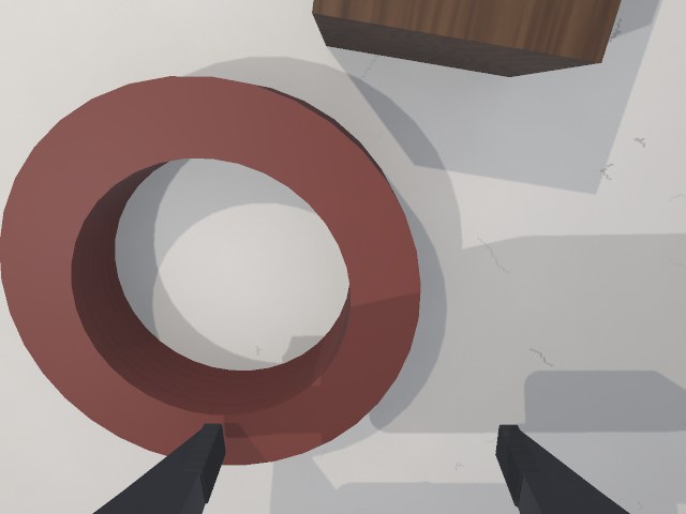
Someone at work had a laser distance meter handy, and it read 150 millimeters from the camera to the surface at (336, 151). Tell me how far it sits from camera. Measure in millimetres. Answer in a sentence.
That's 150 millimeters.
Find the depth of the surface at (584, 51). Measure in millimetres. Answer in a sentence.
That's 108 millimeters.
